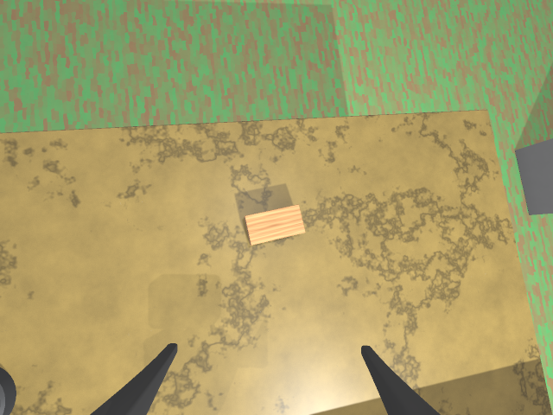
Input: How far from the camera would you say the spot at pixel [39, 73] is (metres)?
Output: 1.122 metres
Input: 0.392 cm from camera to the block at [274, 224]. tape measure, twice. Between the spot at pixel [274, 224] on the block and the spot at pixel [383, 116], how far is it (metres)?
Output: 0.297 metres
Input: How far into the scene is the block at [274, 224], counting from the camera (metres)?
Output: I think there's been a mix-up: it looks like 0.392 metres, not 0.392 cm.
